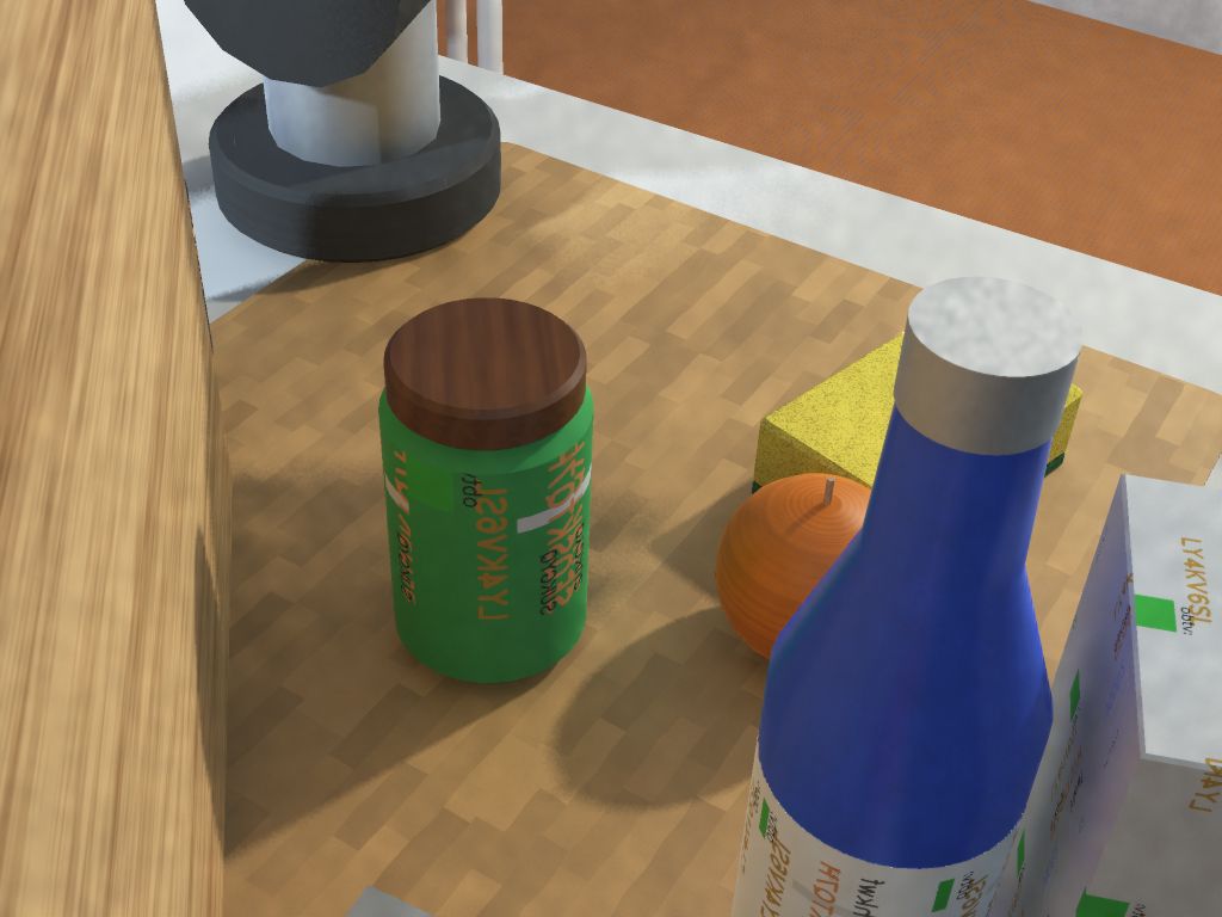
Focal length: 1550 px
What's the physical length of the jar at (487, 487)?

123 mm

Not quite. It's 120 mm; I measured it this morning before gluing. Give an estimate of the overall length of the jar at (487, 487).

120 mm

